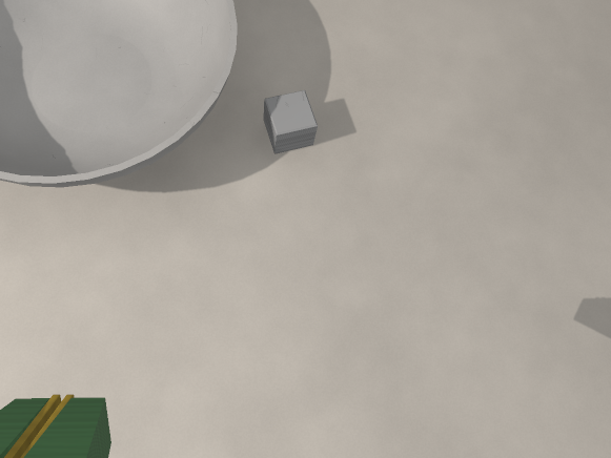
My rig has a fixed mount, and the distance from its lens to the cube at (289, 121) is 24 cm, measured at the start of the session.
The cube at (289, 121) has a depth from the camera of 24 cm.
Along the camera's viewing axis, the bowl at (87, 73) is 26 cm out.
